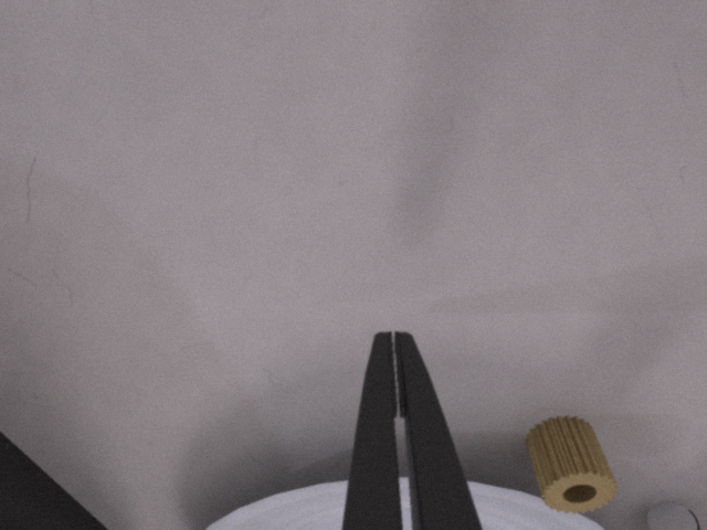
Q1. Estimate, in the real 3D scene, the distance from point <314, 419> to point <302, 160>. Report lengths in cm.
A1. 10.2

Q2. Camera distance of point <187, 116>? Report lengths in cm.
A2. 12.3

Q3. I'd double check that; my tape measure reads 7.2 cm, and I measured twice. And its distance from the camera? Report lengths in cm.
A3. 7.2

